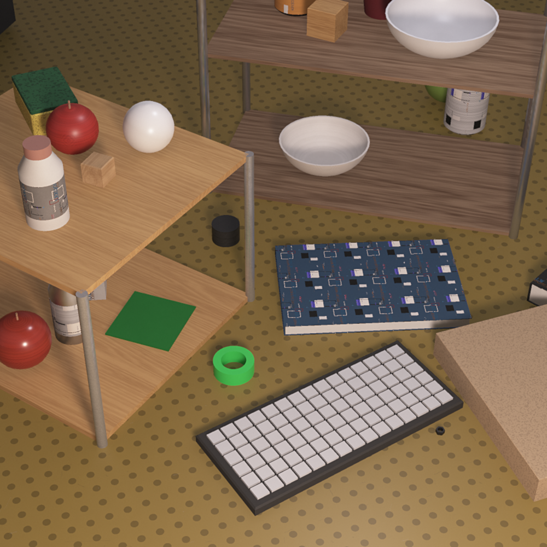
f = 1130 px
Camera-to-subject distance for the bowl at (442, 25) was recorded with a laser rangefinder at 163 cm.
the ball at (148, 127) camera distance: 135 cm.
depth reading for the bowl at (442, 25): 163 cm.
